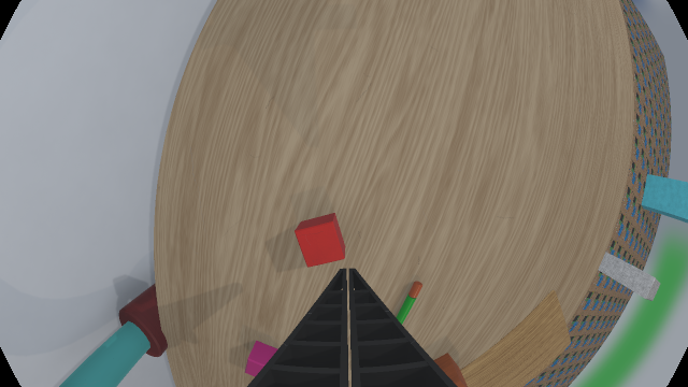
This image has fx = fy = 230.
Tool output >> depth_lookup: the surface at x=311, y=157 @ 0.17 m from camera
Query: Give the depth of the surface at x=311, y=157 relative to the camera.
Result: From what you told me, 0.17 m.
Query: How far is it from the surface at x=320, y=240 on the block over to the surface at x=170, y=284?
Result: I get 0.195 m.
